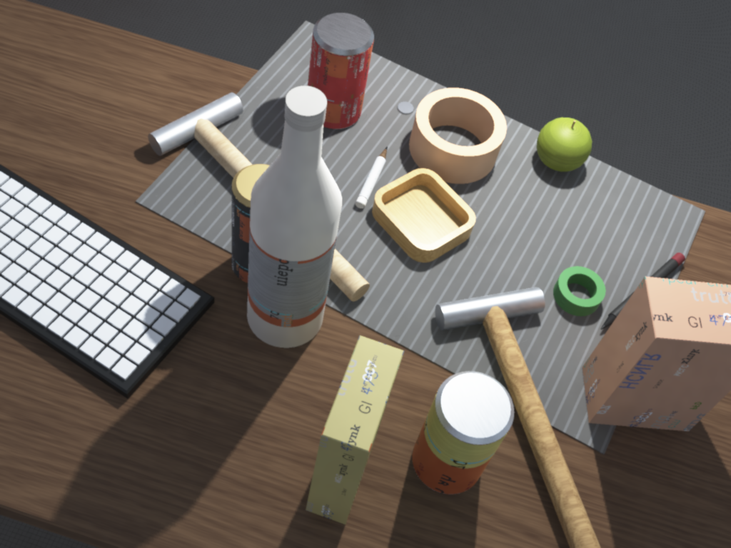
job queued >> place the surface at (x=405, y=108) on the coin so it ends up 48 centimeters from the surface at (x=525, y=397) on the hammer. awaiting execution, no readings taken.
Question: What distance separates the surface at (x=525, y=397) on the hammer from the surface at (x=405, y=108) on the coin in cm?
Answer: 40.2 centimeters

